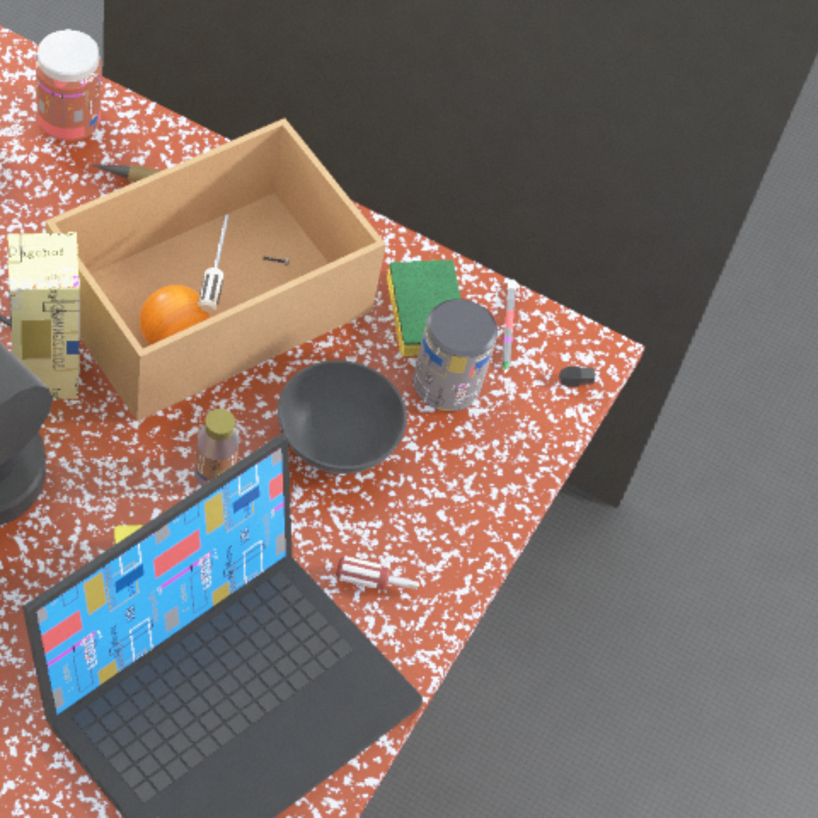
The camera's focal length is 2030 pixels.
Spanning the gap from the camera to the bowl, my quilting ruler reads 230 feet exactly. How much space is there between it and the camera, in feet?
About 7.1 feet, going by the photo. Is 230 feet a typo?
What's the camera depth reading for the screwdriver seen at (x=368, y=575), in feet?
About 6.7 feet
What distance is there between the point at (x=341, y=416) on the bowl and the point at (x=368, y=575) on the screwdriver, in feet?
About 0.7 feet
